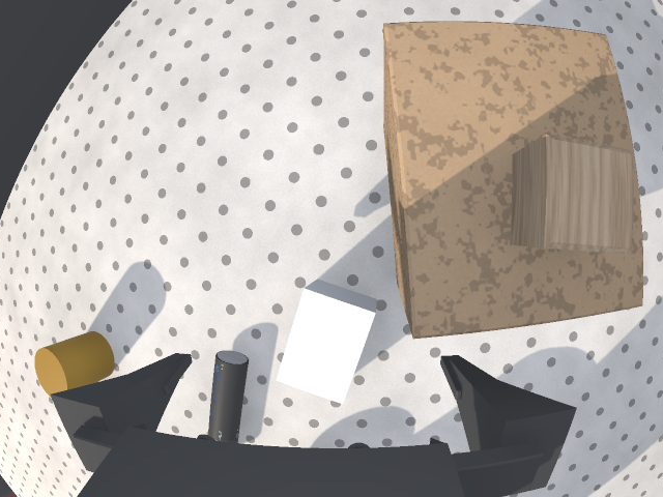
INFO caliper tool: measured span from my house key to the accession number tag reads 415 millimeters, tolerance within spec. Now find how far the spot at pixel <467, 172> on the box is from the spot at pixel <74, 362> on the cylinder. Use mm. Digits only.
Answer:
225
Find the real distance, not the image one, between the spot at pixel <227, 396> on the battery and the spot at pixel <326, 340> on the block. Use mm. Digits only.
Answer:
71
